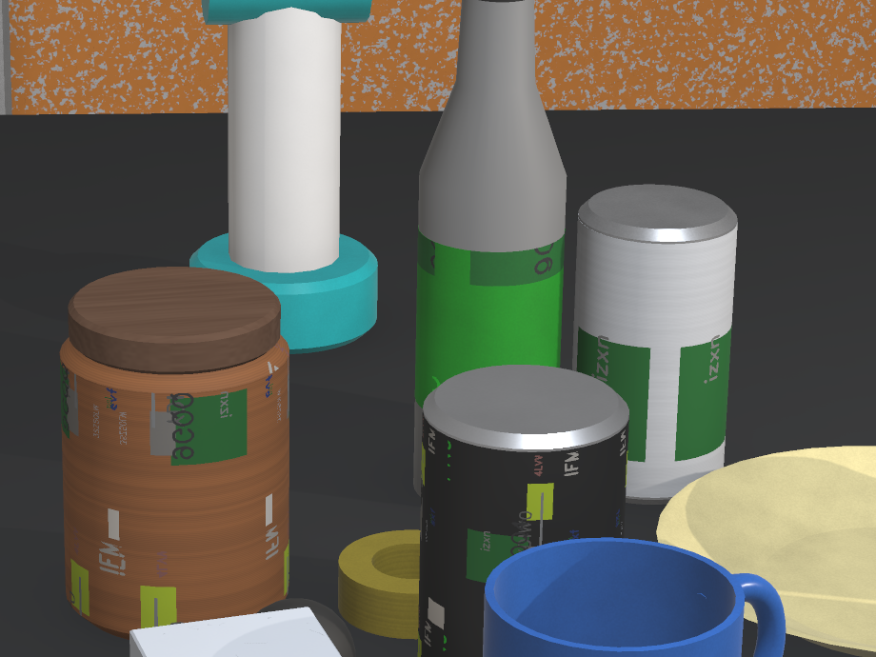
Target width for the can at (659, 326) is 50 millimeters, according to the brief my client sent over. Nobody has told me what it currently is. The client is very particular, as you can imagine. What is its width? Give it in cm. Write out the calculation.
Distance: about 127.3 cm
Opposite edges: (573, 340), (729, 349)
Span in the image = sqrt((729 - 573)^2 + (349 - 340)^2) = 156 px
Focal length: about 3070 px
True span = distance * span in the image / focal length = 127.3 * 156 / 3070 = 6.5 cm
